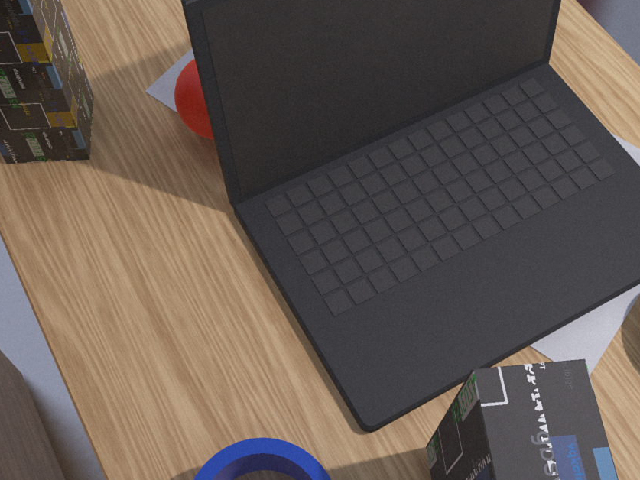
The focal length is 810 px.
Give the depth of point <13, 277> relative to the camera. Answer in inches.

approx. 58.8 in

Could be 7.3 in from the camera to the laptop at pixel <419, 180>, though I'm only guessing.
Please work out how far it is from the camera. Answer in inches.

approx. 25.5 in

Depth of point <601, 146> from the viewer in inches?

approx. 26.4 in

